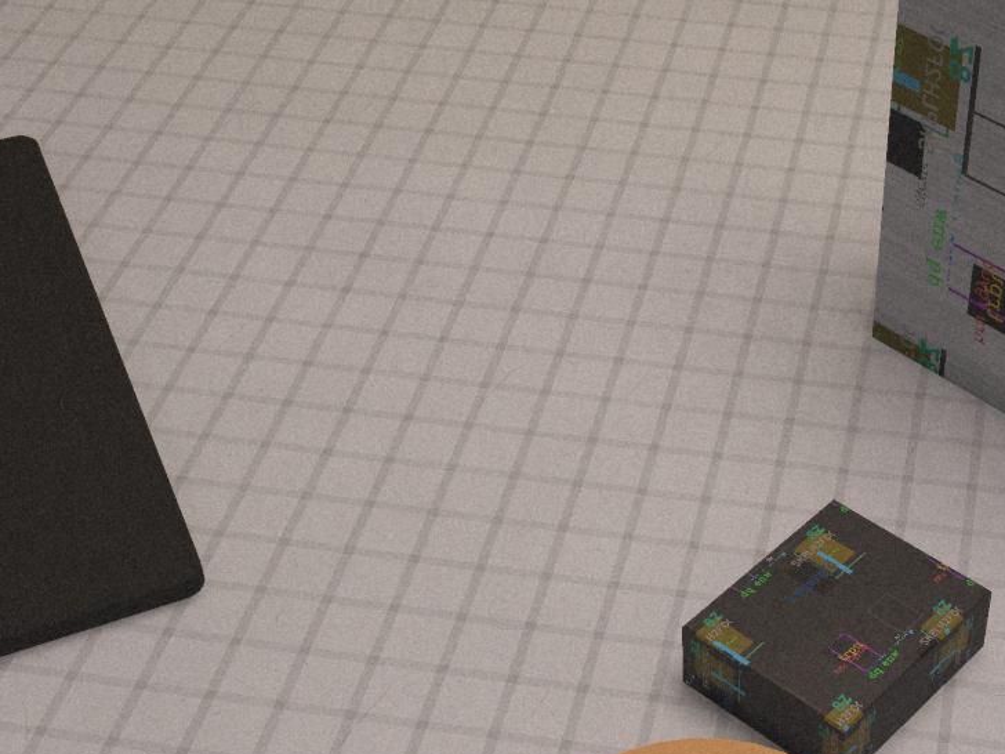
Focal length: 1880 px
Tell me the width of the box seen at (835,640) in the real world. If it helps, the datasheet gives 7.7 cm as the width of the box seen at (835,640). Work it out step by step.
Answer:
Real size ≈ 7.7 cm (from the question)
So the width is 7.7 cm.
